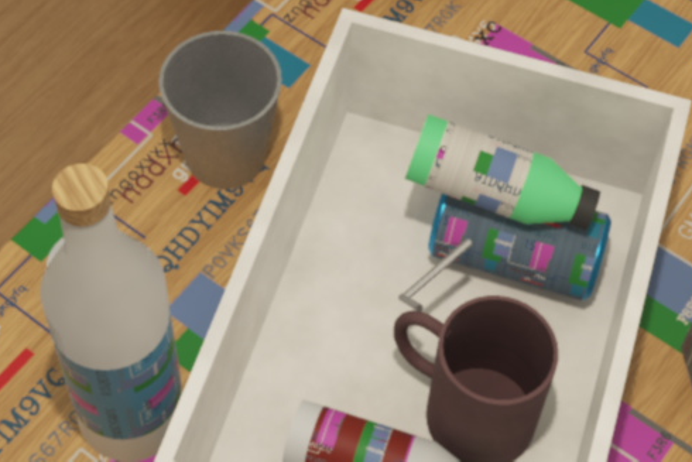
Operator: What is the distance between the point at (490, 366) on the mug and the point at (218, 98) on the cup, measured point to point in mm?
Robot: 298 mm.
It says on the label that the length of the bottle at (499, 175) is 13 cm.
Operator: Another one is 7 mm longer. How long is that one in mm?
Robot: 137 mm.
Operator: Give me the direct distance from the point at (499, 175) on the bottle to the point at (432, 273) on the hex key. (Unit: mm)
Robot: 81 mm.
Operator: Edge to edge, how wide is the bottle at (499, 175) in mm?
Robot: 48 mm.
